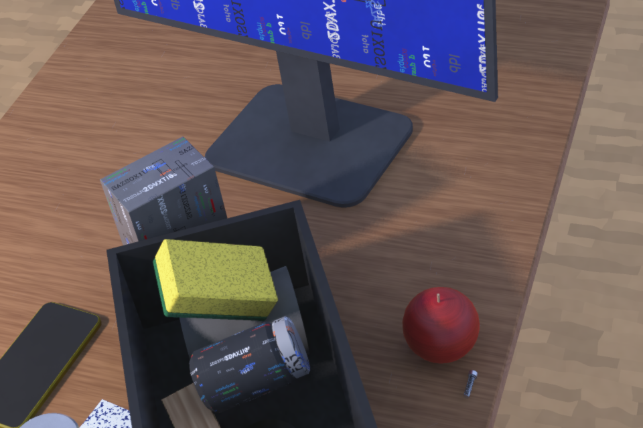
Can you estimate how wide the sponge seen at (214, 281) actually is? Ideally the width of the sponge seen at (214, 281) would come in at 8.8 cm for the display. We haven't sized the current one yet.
~7.2 cm

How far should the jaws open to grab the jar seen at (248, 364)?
~6 cm

